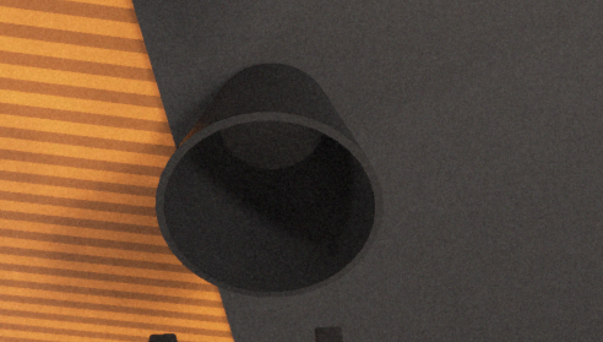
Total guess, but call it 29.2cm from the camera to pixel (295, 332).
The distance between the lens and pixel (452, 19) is 23.4cm.
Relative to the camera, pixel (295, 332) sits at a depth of 33.6cm.
